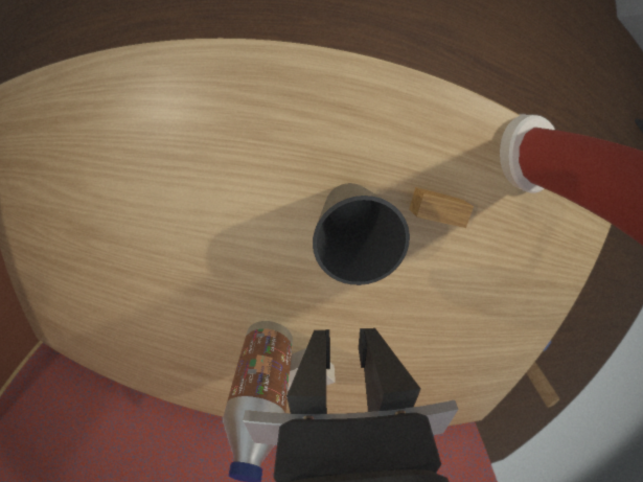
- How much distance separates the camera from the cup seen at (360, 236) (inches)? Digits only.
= 10
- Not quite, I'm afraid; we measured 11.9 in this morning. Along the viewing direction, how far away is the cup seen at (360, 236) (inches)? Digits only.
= 11.9
